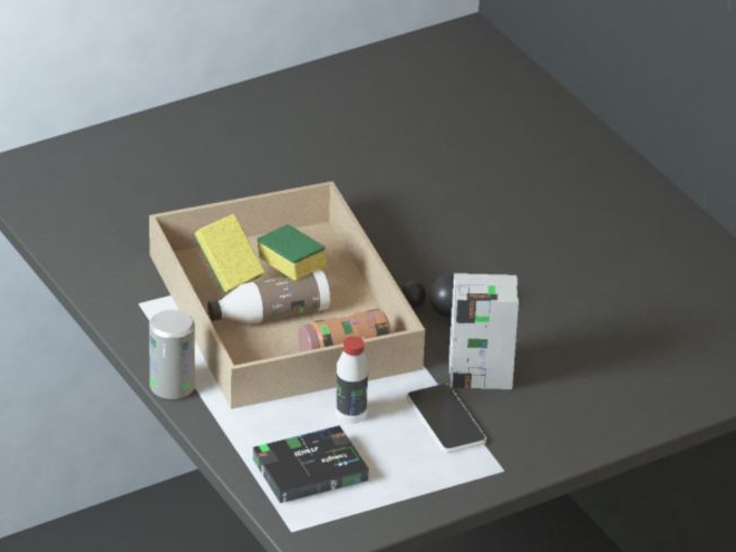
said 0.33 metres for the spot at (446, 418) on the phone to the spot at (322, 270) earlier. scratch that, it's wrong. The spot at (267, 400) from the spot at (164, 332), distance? 0.19 metres
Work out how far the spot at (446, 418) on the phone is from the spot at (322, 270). 0.4 metres
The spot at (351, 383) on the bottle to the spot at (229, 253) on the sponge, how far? 0.34 metres
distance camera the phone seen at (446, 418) 4.59 metres
